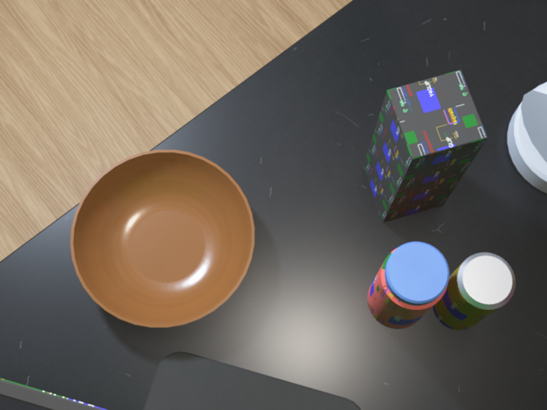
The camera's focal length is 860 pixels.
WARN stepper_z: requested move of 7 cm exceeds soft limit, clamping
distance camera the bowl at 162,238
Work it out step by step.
Real size ≈ 18.8 cm
Endpoints: (70, 238), (254, 238)
Size in the image = 254 − 70 = 184 px
Depth = focal length × real size / size in the image = 860 × 18.8 / 184 = 87.9 cm
